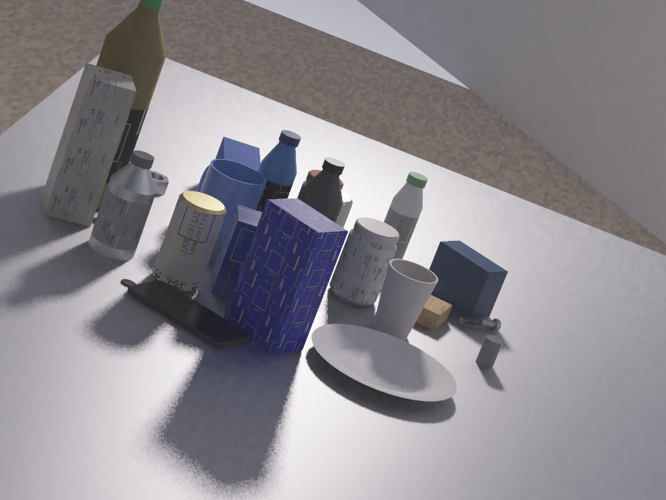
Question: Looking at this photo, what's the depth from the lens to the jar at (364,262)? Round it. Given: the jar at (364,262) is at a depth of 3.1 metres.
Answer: 3.1 metres from the camera.

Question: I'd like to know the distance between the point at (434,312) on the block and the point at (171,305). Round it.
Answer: I get 0.5 metres.

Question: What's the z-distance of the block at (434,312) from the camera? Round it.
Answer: The depth is 3.1 metres.

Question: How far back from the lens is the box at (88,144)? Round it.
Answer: That's 3 metres.

